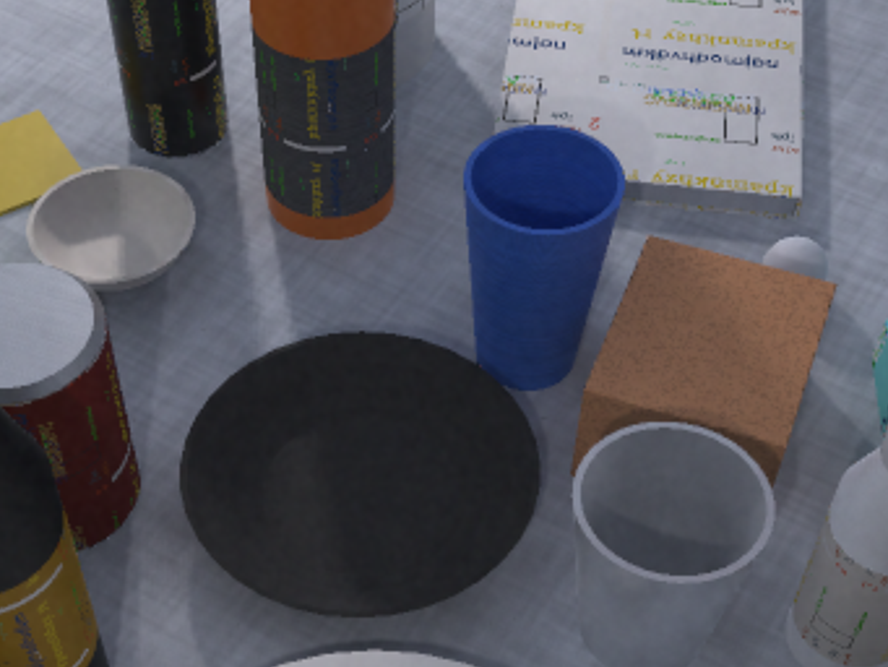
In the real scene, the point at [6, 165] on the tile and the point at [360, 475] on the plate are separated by 10.9in, point to point.
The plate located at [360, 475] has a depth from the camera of 27.2in.
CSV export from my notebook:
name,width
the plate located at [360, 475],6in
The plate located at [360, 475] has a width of 6in.
